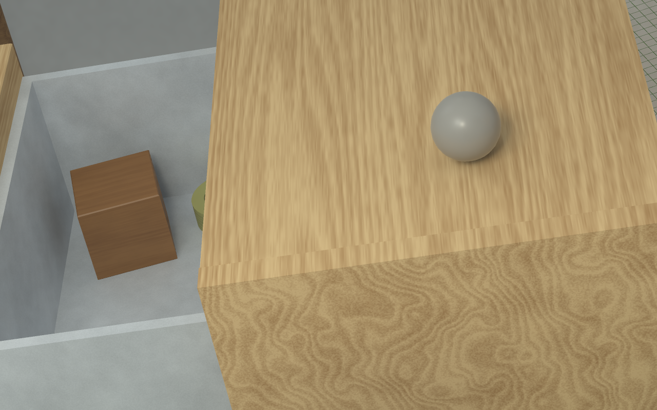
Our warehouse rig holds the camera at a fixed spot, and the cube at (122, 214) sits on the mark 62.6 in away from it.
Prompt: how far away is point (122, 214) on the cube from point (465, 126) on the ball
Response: 16.1 in

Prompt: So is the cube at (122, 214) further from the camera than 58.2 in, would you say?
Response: yep

